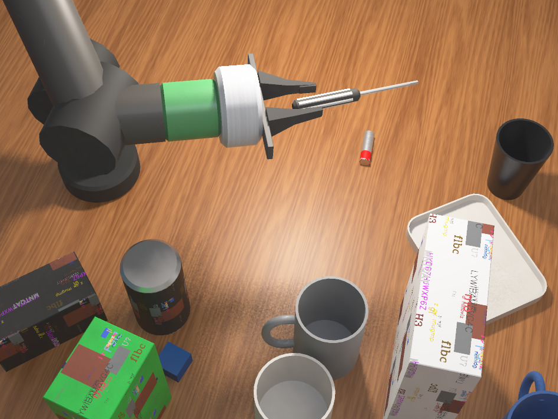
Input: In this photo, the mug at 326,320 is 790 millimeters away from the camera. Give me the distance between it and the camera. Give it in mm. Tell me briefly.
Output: The mug at 326,320 is at a depth of 790 millimeters.
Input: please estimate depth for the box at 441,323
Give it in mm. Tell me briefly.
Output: The depth of the box at 441,323 is 592 millimeters.
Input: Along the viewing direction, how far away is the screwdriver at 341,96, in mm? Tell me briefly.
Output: The camera is separated from the screwdriver at 341,96 by 693 millimeters.
